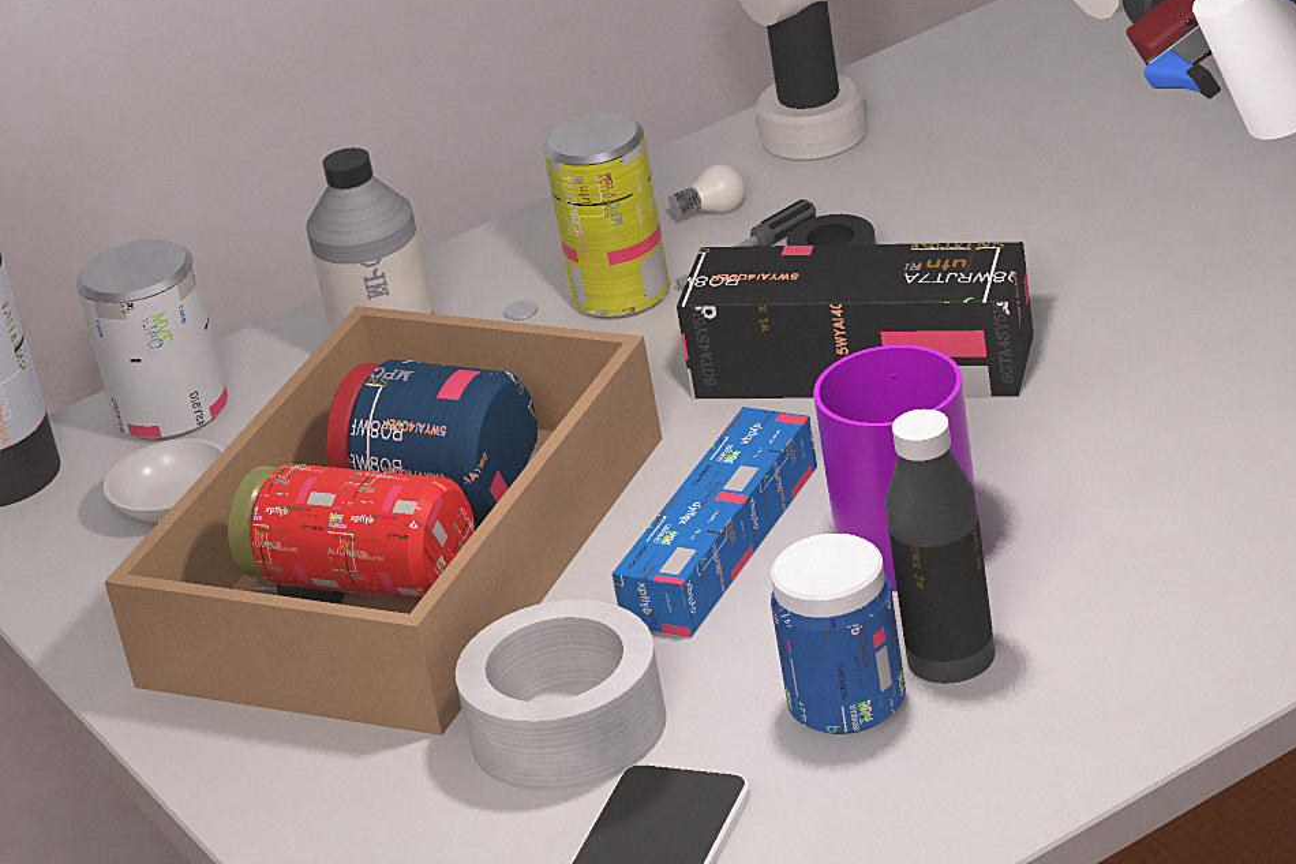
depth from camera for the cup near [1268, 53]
approximately 6.5 feet
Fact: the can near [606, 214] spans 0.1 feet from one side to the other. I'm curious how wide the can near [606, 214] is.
0.1 feet
